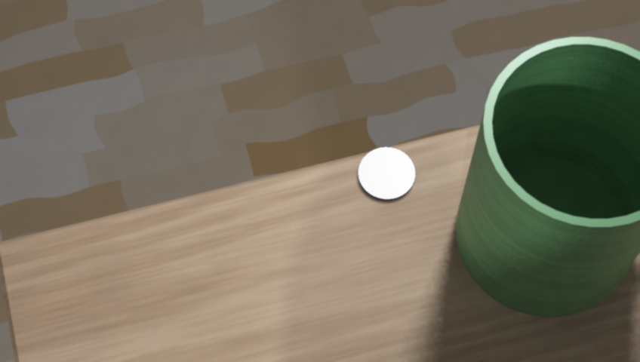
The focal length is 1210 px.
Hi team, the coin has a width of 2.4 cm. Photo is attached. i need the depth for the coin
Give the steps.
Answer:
Physical size = 2.4 cm, as given
Endpoints: (358, 173), (414, 173)
Size in pixels = 414 - 358 = 56 px
Distance = focal length * physical size / size in pixels = 1210 * 2.4 / 56 = 51.9 cm
